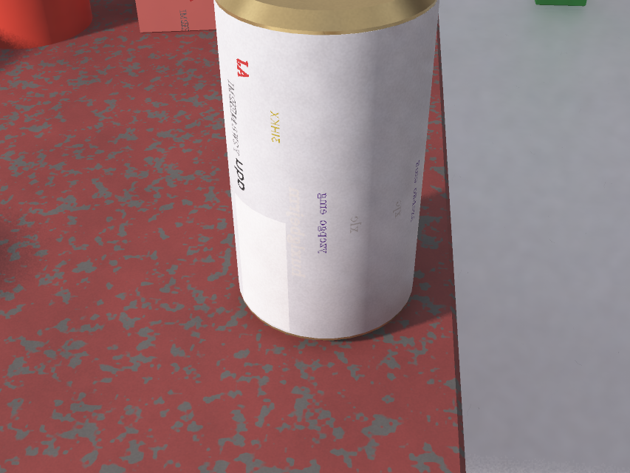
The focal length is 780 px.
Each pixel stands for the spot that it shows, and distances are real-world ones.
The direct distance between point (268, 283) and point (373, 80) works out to 3 in.
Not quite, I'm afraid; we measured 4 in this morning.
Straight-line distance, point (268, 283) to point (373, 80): 4 in.
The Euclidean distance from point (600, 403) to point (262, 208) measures 53 in.
